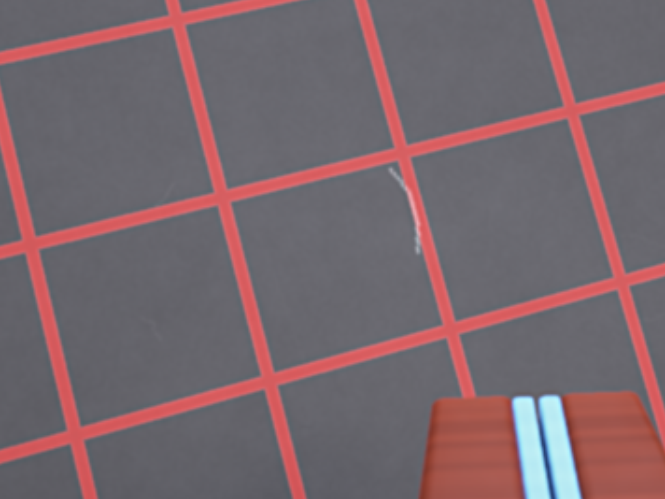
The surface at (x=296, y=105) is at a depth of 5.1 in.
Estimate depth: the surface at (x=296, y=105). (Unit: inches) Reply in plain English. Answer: The camera is 5.1 in from the surface at (x=296, y=105).
